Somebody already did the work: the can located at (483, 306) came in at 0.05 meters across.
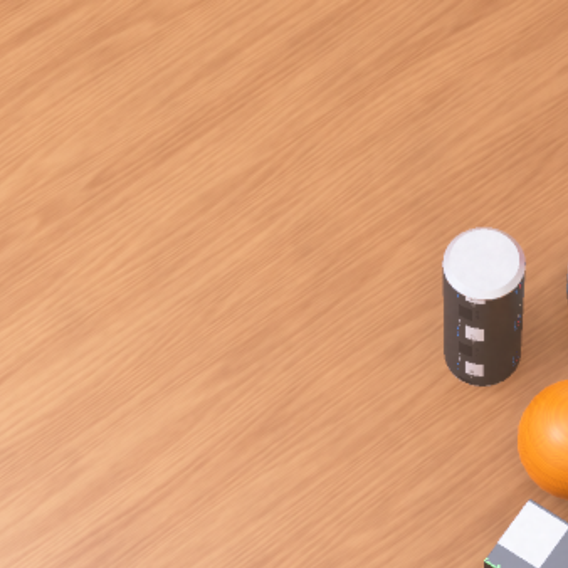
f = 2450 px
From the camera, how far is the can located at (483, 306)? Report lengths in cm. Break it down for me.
Actual size = 5.0 cm (as stated)
Edges: (444, 306), (521, 306)
Size in the image = 521 - 444 = 77 px
Distance = focal length * actual size / size in the image = 2450 * 5.0 / 77 = 159.1 cm
